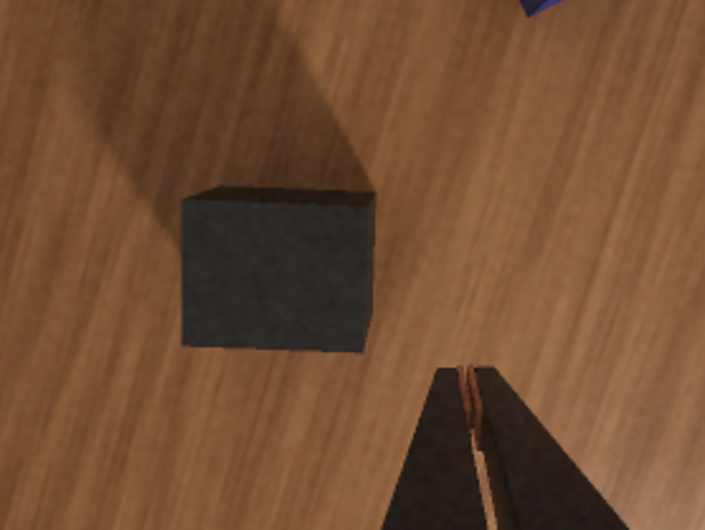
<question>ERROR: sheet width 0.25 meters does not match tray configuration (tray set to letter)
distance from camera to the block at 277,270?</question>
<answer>approximately 0.17 meters</answer>
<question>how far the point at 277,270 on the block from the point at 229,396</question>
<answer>approximately 0.06 meters</answer>
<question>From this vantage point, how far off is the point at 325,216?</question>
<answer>approximately 0.16 meters</answer>
